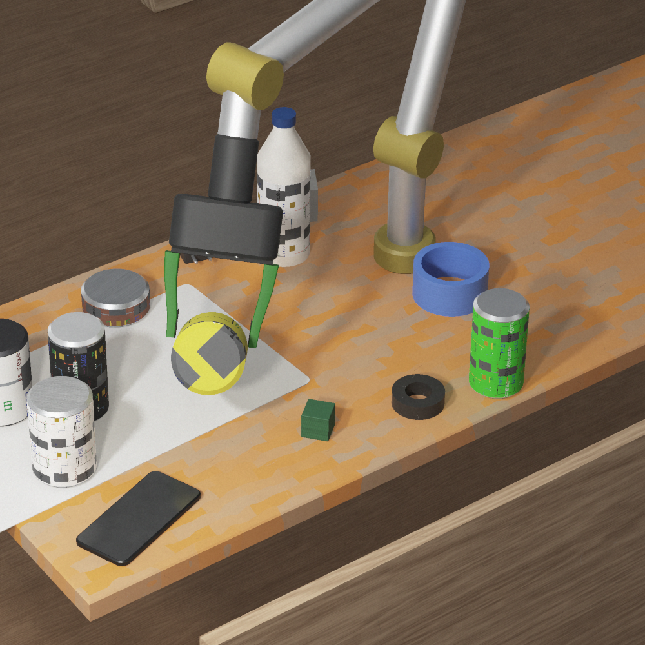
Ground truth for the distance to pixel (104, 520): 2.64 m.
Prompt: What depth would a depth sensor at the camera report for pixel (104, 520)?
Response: 2.64 m.

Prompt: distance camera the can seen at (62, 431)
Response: About 2.64 m.

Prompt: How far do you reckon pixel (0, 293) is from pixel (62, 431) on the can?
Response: About 1.85 m.

